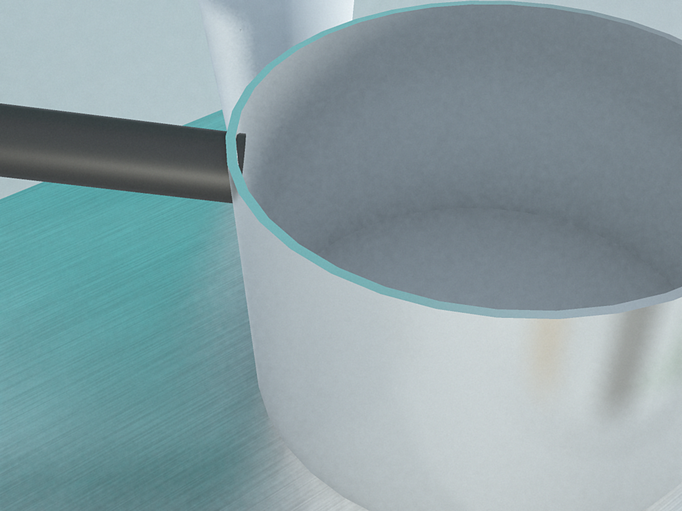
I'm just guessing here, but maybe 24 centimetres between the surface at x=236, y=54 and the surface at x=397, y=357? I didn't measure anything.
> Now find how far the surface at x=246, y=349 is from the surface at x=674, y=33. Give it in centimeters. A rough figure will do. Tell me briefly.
About 286 centimetres.
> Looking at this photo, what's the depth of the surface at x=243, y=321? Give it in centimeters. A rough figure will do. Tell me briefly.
39 centimetres from the camera.
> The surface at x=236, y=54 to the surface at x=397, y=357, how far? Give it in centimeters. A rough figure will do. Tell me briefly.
Close to 18 centimetres.
